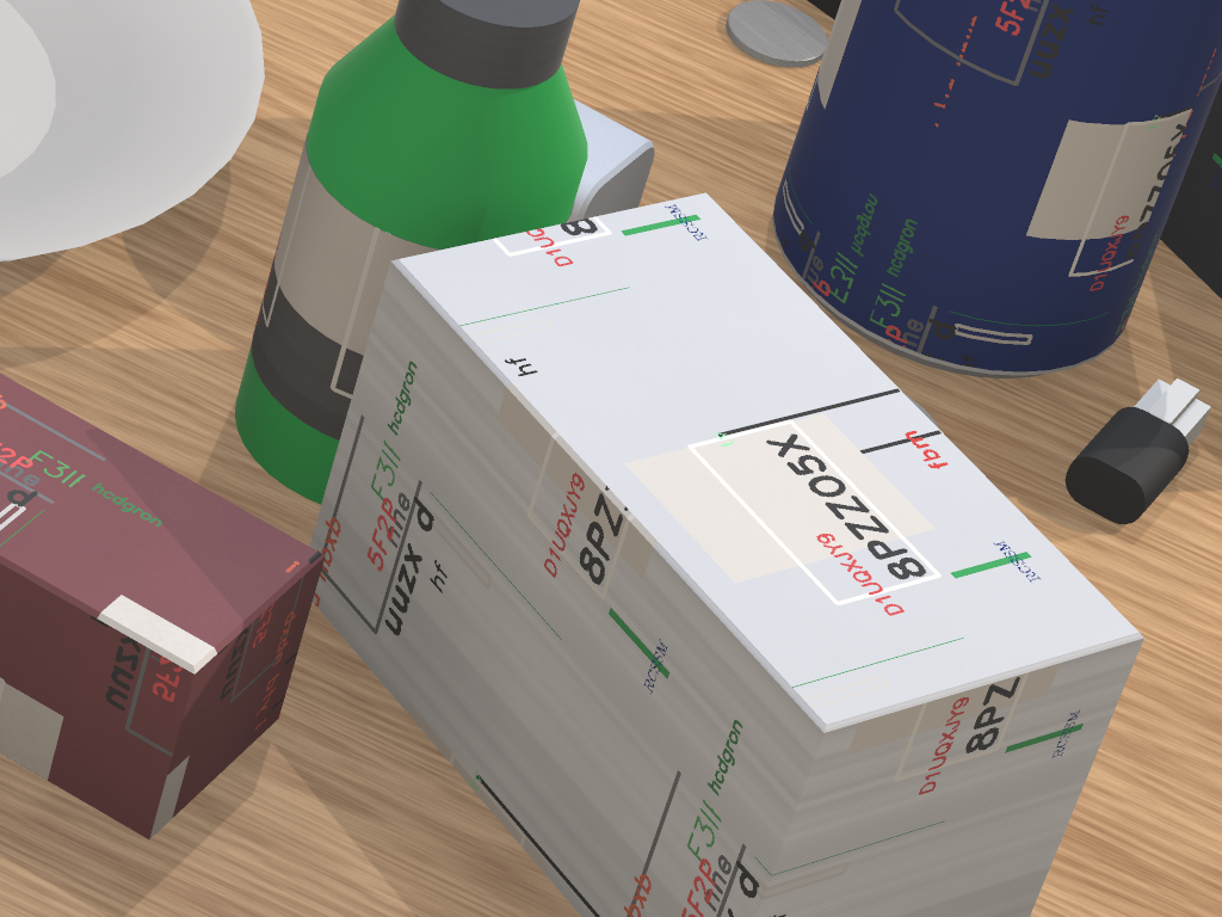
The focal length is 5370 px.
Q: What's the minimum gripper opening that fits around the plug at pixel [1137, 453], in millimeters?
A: 16 mm.
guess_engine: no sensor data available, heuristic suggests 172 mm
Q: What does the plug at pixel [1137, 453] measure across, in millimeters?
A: 16 mm.
